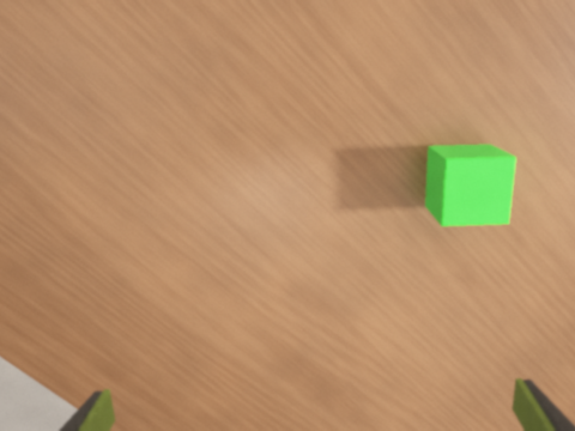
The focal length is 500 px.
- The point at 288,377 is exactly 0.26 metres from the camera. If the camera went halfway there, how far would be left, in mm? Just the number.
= 130
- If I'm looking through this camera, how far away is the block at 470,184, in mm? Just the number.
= 196
